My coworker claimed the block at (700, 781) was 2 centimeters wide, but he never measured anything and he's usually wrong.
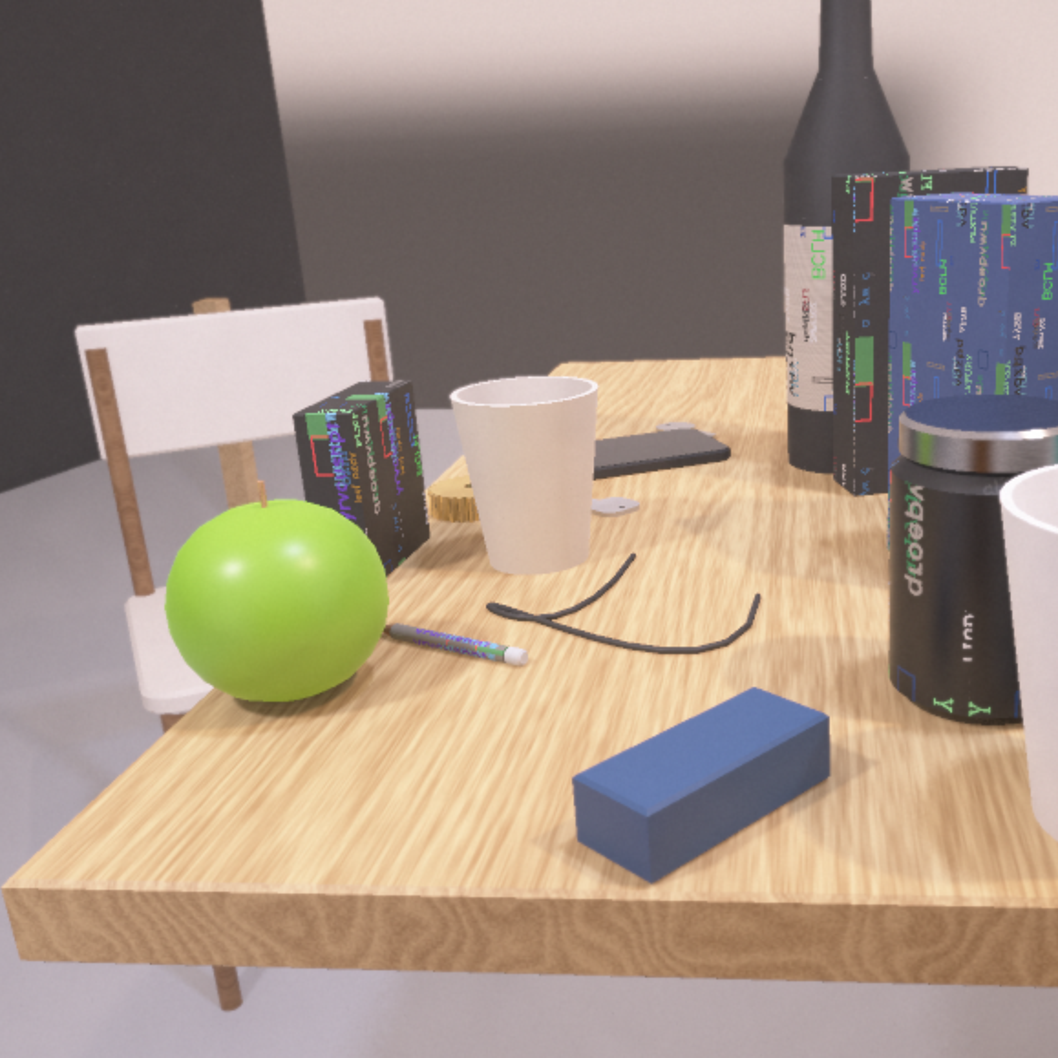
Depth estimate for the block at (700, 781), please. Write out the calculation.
True span ≈ 3.8 cm
Edges: (677, 726), (731, 834)
Span in pixels = √((731 - 677)² + (834 - 726)²) = 121 px
Focal length ≈ 1200 px
Depth = focal length × true span / span in pixels = 1200 × 3.8 / 121 = 37.7 cm
